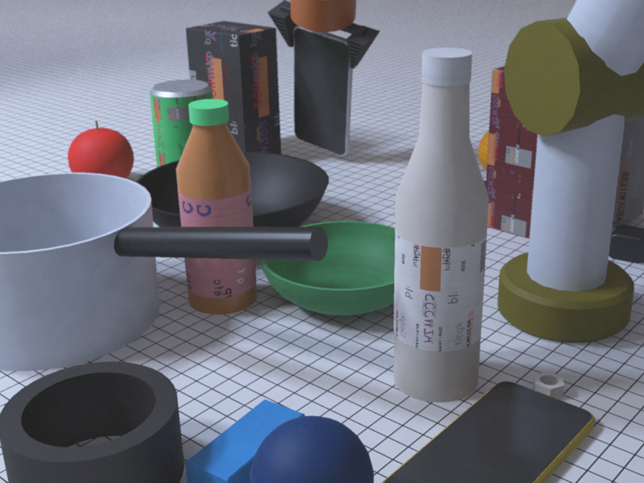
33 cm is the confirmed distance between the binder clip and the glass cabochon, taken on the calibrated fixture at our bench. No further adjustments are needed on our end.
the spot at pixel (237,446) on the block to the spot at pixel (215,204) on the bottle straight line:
21.9 cm.
